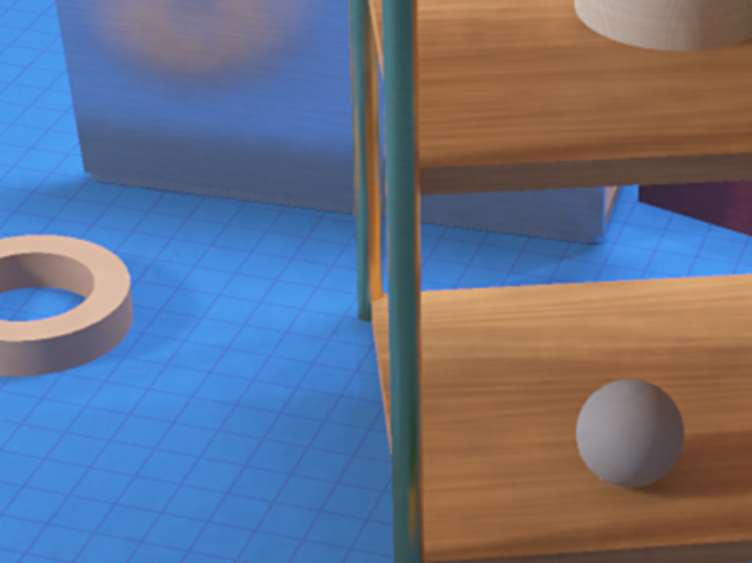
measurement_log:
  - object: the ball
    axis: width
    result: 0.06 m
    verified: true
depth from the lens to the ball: 1.37 m
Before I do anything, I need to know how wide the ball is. 0.06 m
